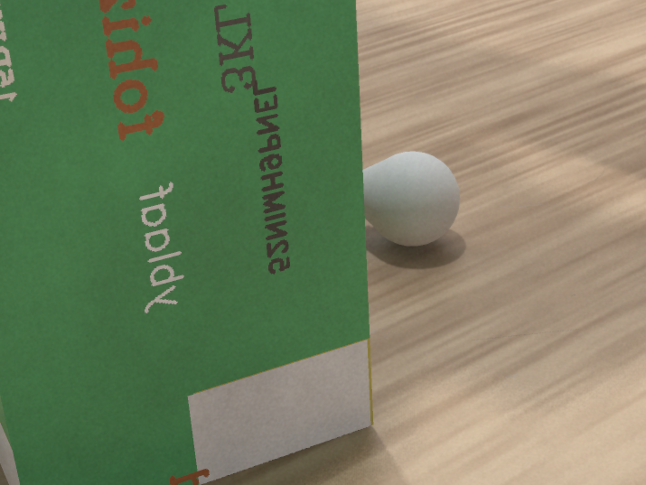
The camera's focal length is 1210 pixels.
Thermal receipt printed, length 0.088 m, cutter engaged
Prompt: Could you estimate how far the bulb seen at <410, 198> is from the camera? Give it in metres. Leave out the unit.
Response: 0.322

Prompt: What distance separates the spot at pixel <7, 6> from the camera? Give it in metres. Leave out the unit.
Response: 0.194

